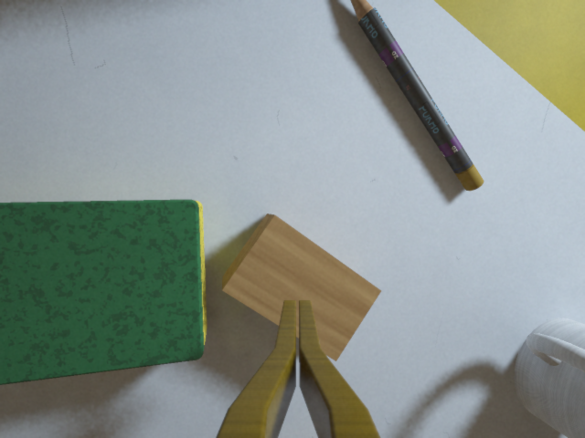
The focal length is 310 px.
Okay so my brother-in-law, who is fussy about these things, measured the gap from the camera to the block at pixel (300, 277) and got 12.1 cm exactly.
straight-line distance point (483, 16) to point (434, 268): 13.6 cm
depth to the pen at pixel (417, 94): 14.5 cm
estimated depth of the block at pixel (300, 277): 12.1 cm
